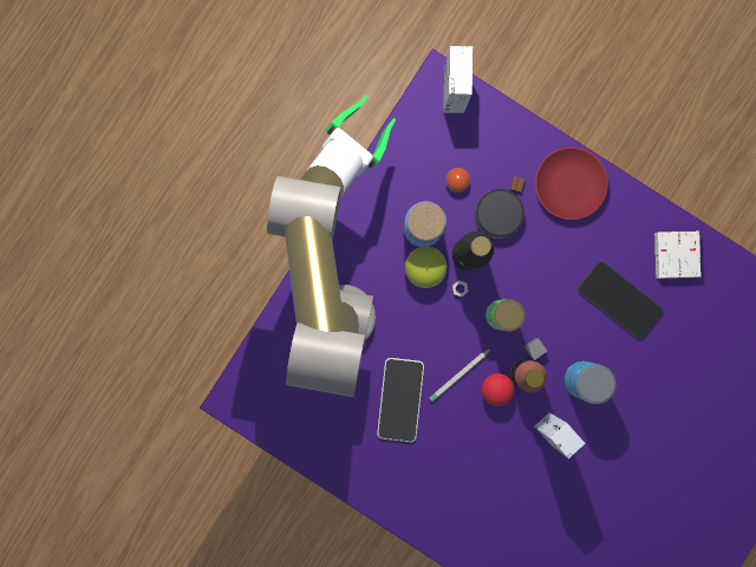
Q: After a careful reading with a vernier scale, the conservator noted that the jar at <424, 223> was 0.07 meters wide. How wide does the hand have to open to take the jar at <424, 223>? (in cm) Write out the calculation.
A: Physical size = 7.0 cm (from the question)
So the width is 7.0 cm.
